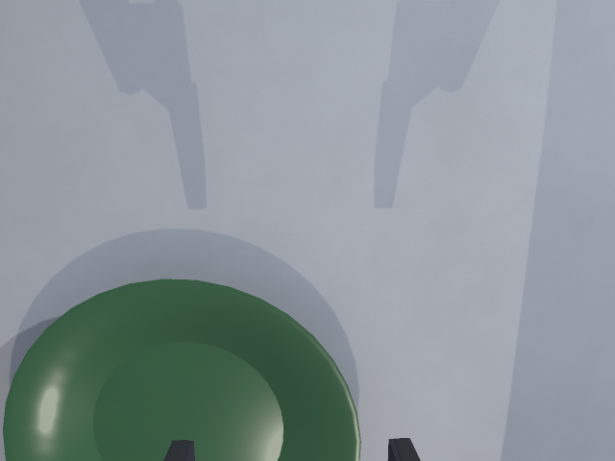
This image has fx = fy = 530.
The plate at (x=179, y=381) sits 269 mm from the camera.
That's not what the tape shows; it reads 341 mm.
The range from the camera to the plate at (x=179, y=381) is 341 mm.
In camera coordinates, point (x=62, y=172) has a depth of 315 mm.
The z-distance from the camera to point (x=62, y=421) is 336 mm.
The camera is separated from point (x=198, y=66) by 305 mm.
